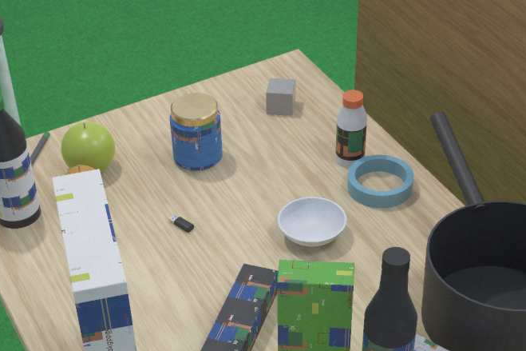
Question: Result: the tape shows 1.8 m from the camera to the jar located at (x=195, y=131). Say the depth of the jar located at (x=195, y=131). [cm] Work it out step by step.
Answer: Depth ≈ 180.0 cm (your figure)
So the depth is 180.0 cm.
